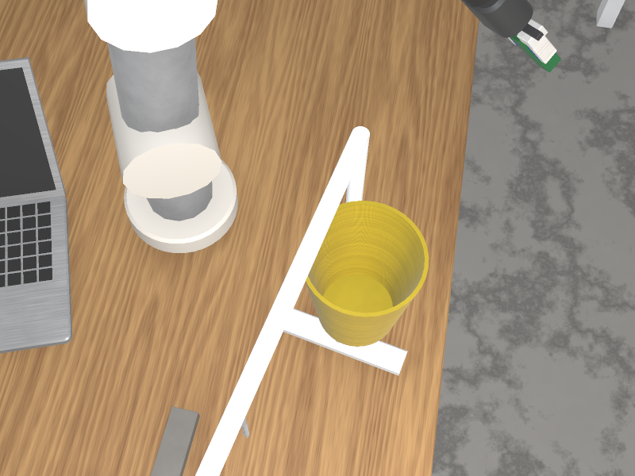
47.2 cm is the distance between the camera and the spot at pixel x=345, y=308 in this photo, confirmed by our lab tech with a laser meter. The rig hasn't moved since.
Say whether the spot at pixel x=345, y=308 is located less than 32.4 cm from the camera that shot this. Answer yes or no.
No

